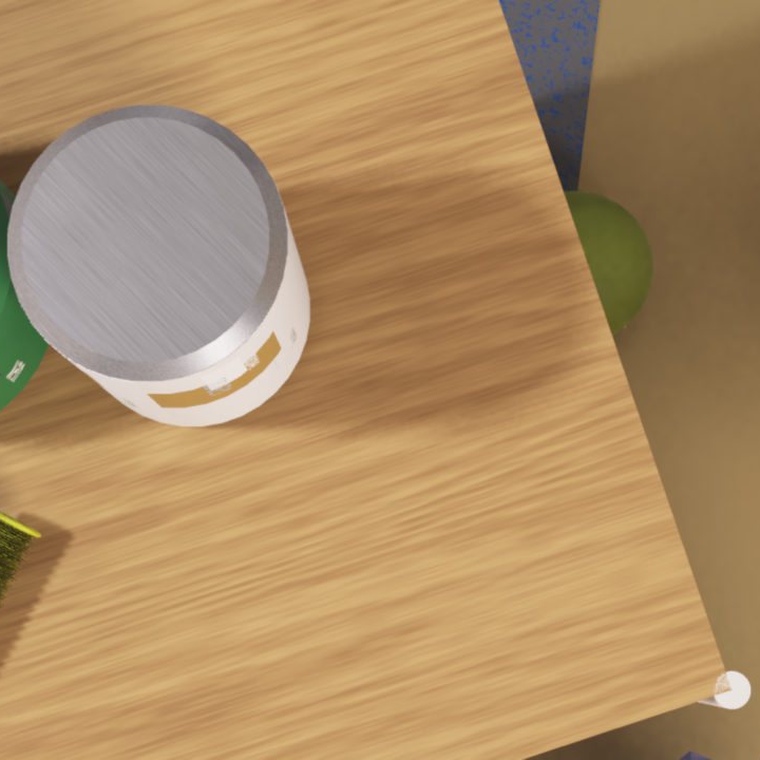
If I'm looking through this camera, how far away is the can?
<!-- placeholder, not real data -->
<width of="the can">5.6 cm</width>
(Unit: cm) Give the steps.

Actual size: about 6.5 cm
Opposite edges: (79, 367), (256, 155)
Size in pixels = sqrt((256 - 79)^2 + (367 - 155)^2) = 276 px
Focal length: about 2320 px
Distance = focal length * actual size / size in pixels = 2320 * 6.5 / 276 = 54.6 cm
